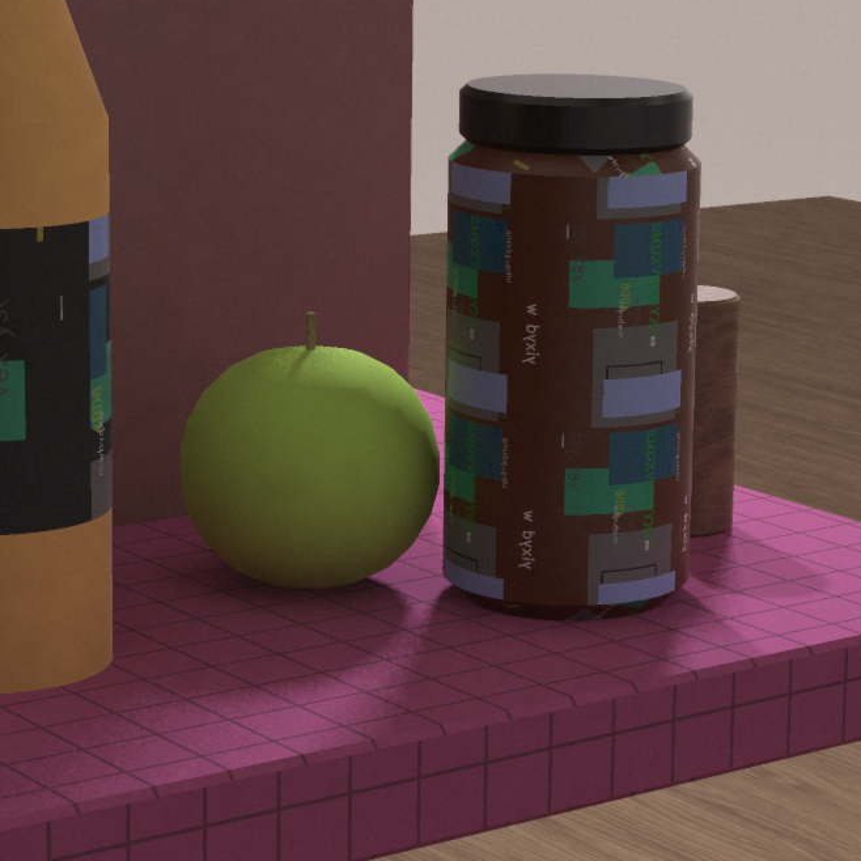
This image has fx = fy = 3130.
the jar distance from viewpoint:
820 millimetres
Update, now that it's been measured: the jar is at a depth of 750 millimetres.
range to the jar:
750 millimetres
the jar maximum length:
135 millimetres
